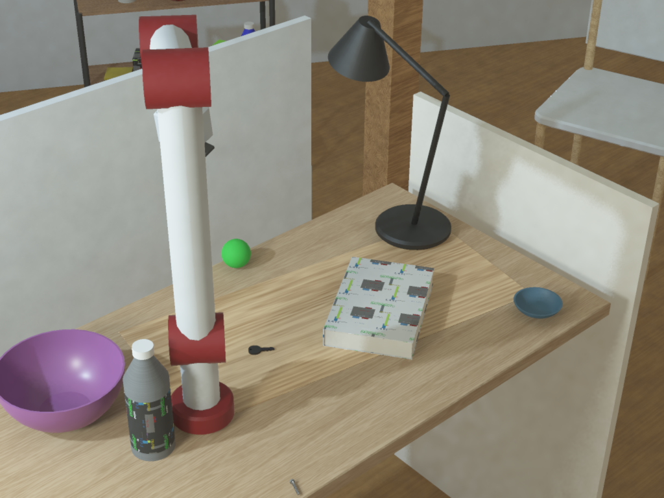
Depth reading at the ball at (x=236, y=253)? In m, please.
Roughly 2.05 m
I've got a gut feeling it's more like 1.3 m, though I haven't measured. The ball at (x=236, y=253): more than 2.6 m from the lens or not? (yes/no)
No
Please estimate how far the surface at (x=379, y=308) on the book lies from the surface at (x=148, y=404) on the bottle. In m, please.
Roughly 0.48 m
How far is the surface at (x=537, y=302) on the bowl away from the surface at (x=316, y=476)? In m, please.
Roughly 0.57 m
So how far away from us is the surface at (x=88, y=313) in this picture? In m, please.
Roughly 2.3 m
